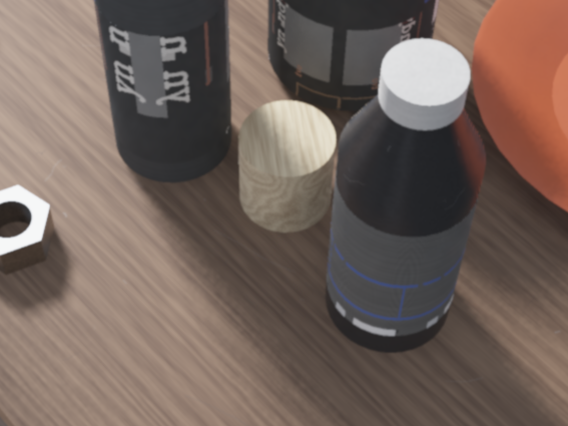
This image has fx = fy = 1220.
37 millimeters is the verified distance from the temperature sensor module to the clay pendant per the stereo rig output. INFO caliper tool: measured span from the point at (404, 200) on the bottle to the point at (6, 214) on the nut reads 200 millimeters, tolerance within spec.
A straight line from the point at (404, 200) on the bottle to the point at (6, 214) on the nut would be 200 millimeters long.
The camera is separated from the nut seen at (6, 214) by 537 millimeters.
